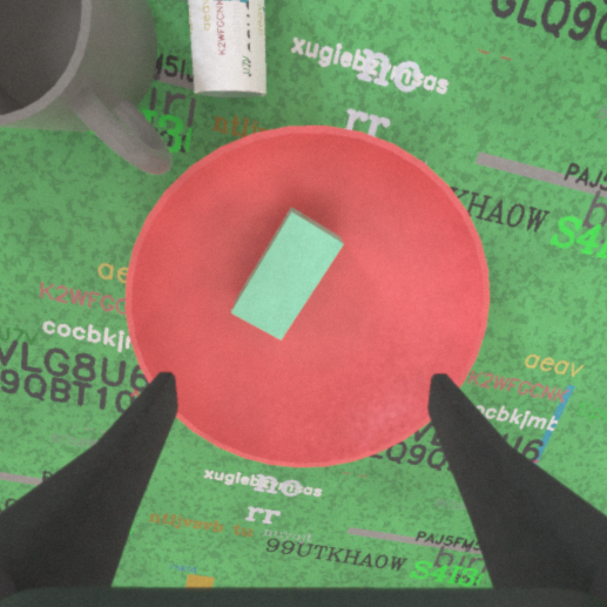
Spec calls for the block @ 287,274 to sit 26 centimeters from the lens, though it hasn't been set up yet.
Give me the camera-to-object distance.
Depth: 23 centimeters.
